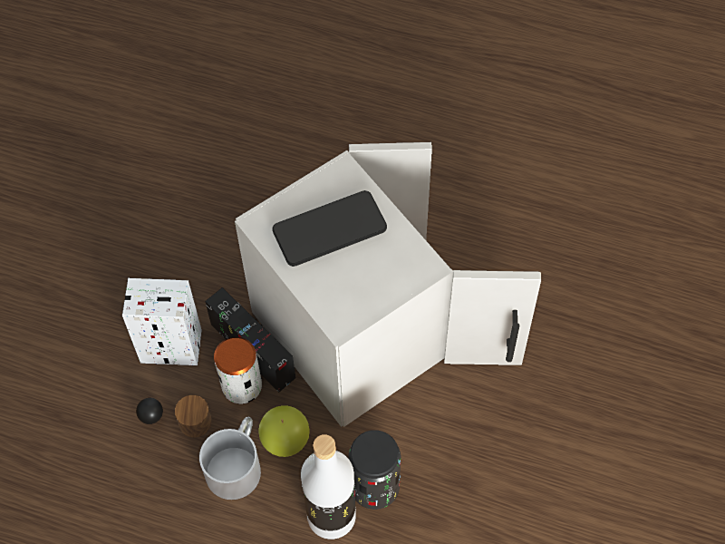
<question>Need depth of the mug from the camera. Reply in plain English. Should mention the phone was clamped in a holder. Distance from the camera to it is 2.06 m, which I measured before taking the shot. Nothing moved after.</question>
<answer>The camera is 2.06 m from the mug.</answer>
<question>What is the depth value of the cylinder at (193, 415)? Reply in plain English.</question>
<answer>Depth: 2.05 m.</answer>
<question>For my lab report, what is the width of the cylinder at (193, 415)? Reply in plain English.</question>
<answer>0.05 m</answer>
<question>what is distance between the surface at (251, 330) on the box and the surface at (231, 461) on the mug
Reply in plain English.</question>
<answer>0.21 m</answer>
